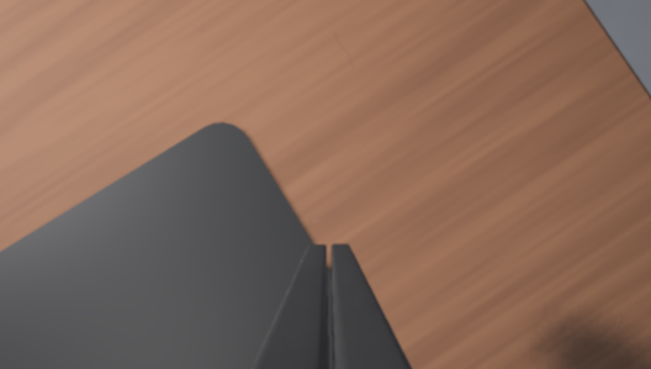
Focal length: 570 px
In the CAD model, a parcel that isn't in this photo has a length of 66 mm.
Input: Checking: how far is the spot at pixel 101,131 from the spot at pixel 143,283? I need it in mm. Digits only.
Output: 50
